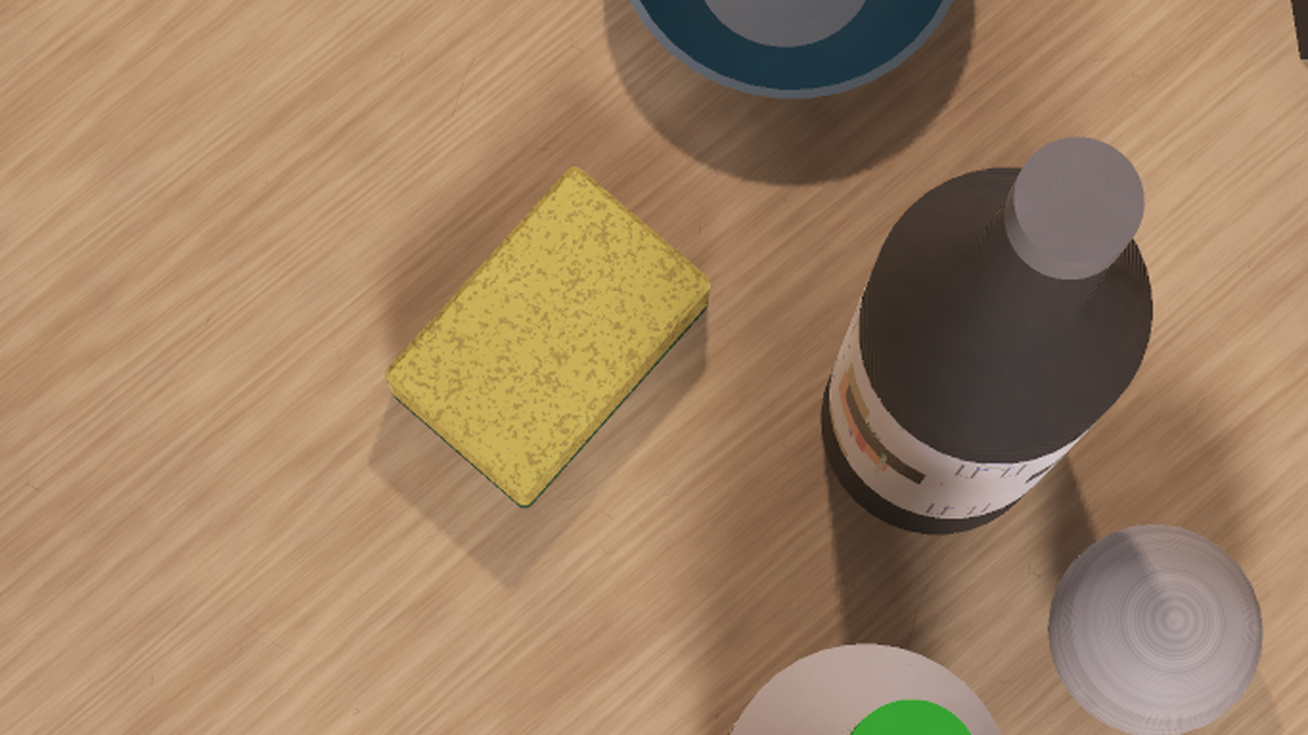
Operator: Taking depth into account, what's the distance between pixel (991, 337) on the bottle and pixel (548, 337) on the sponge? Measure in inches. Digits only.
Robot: 9
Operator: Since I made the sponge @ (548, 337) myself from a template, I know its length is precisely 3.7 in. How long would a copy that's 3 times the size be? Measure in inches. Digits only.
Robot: 11.1
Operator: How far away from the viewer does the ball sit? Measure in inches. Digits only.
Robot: 34.4
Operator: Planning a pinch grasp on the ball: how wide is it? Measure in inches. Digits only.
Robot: 2.5
